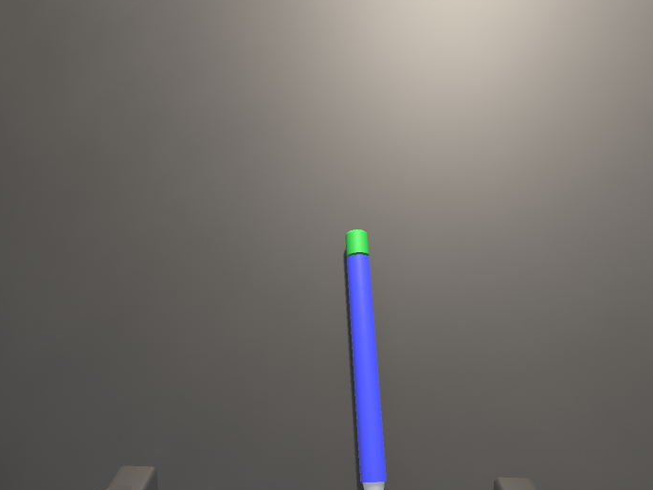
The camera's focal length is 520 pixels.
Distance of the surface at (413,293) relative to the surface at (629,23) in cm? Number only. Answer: 15.5
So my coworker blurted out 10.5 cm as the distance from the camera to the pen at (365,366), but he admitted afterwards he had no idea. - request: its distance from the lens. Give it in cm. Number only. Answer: 19
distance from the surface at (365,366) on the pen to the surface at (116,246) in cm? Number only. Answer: 12.7
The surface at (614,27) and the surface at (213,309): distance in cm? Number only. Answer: 21.3
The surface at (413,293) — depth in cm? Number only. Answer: 20.5
